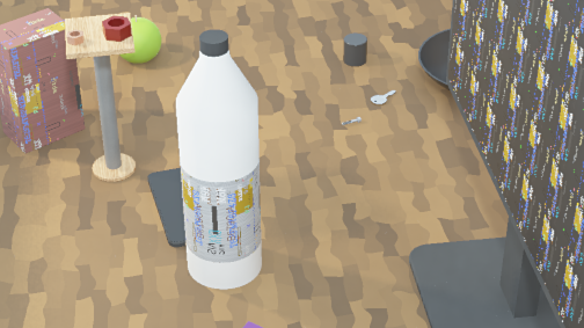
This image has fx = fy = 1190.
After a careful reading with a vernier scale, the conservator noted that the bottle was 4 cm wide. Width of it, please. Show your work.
Real span = 4.0 cm, as given
Answer: 4.0 cm
